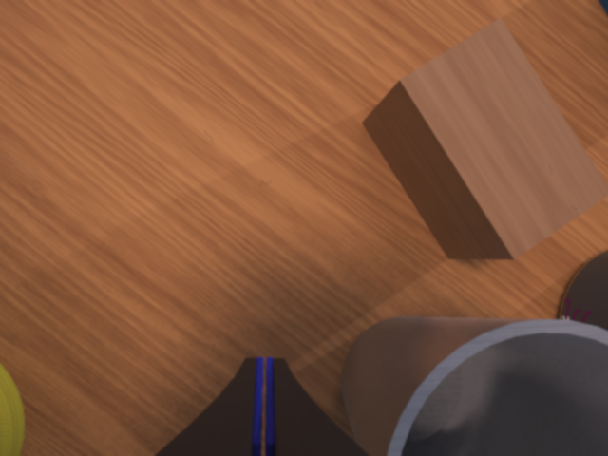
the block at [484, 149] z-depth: 17 cm.
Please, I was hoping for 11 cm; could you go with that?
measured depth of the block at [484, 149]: 17 cm.
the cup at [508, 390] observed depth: 18 cm.
